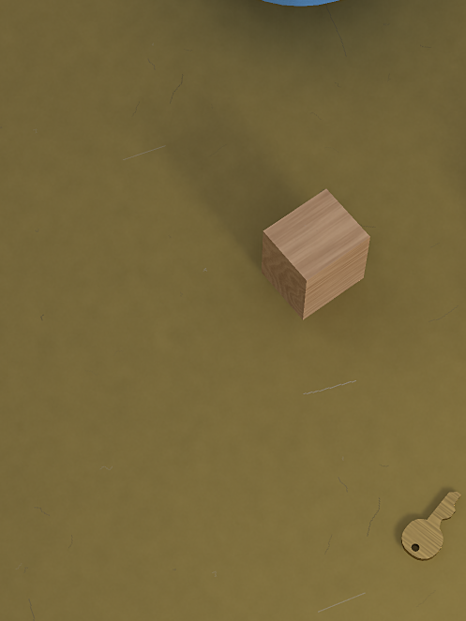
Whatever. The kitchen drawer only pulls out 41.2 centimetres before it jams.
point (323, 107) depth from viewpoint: 89.1 centimetres
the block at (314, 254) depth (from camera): 79.8 centimetres
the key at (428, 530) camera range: 77.8 centimetres
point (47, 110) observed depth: 89 centimetres
